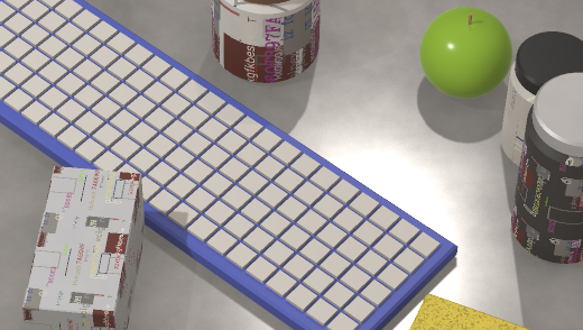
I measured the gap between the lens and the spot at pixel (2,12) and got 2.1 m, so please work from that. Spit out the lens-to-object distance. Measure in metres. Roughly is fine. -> 2.1
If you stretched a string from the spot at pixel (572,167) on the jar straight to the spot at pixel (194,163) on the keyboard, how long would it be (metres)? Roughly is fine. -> 0.4
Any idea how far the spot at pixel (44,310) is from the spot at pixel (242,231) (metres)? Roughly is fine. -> 0.2
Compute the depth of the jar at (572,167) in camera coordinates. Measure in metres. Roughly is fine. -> 1.8
